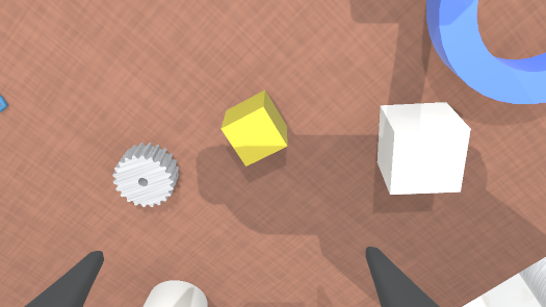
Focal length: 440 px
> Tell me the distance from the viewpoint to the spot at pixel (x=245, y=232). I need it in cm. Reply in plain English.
About 32.8cm.
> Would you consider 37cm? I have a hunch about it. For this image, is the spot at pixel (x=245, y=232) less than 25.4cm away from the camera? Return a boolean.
false
